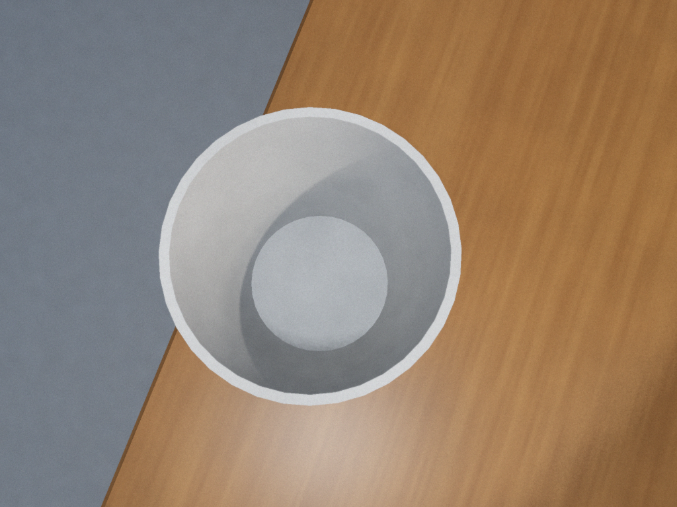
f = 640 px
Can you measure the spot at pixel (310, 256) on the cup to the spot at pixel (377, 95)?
7.8 centimetres

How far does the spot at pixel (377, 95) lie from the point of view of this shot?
28.3 centimetres

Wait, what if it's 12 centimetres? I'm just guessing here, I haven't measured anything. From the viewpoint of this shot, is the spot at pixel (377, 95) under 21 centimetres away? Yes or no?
no

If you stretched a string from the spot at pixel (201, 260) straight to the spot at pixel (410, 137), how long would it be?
11.4 centimetres

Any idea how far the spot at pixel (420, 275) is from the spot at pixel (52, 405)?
103.8 centimetres

